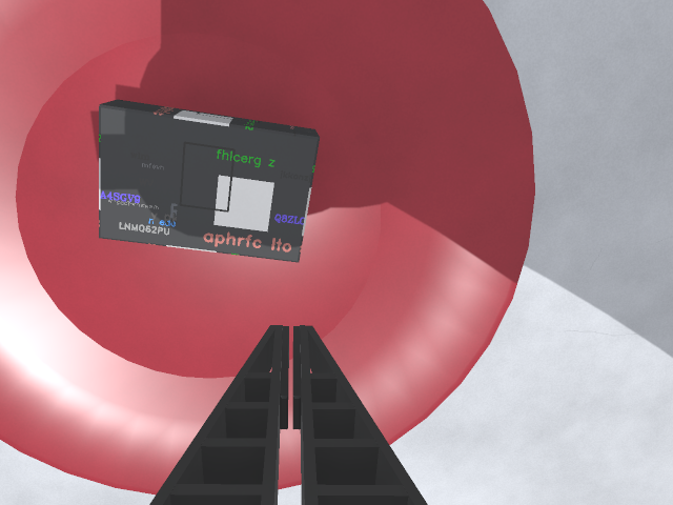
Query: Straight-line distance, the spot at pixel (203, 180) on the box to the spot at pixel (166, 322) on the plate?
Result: They're about 7.4 cm apart.
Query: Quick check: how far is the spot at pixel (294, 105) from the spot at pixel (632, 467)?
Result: About 26 cm, straight-line.
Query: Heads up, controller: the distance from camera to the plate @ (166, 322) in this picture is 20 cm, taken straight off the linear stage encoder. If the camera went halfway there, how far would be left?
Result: Going by the figure you gave, it's 10 cm.
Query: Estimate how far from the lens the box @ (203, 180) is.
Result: Depth: 15.9 cm.
